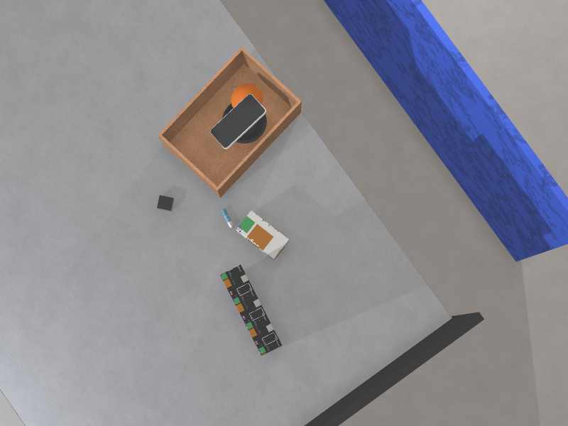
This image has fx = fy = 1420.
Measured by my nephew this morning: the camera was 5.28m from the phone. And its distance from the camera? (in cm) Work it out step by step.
Depth = 528.0 cm (from the question)
There's nothing to calculate: the depth is 528.0 cm.
